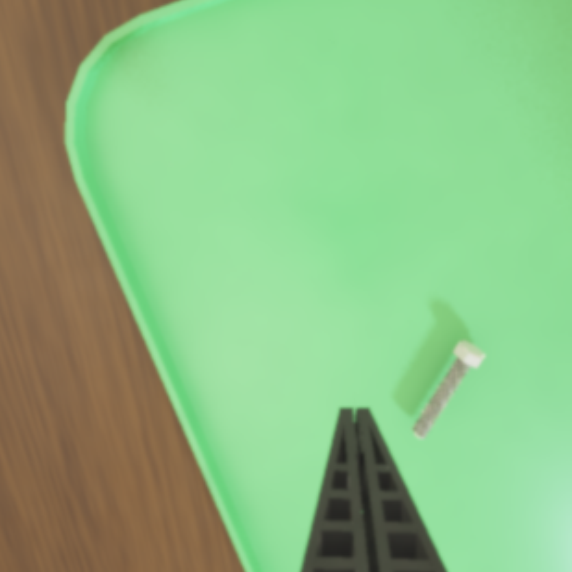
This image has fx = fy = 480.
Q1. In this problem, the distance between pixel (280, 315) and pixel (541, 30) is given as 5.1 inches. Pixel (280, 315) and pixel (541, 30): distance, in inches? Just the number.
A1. 5.1

